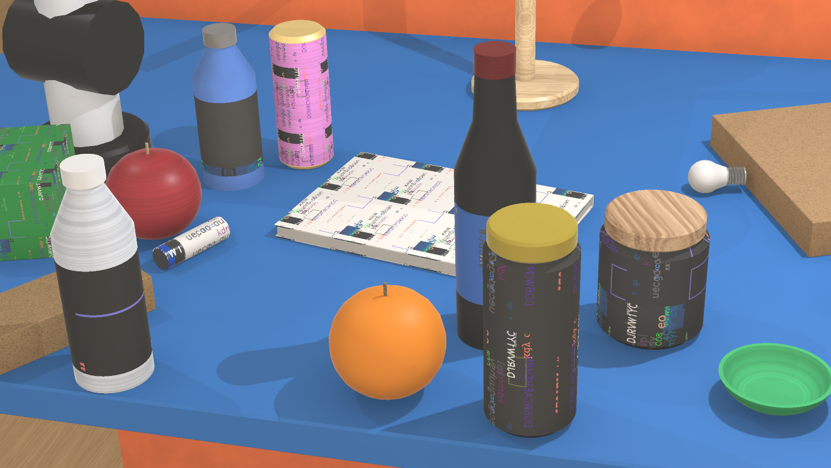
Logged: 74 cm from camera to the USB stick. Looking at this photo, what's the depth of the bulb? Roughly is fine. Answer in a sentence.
The bulb sits 126 cm from the camera.
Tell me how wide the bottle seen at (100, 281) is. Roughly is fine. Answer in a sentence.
The width of the bottle seen at (100, 281) is 6 cm.
